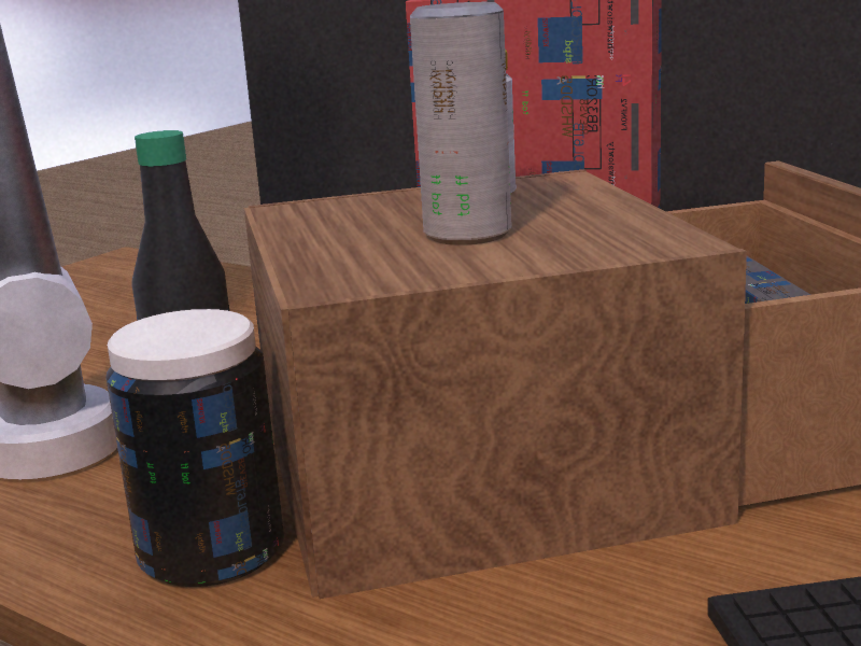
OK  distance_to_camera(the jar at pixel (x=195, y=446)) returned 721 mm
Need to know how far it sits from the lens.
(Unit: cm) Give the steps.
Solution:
Distance = 72.1 cm (your figure)
So the depth is 72.1 cm.
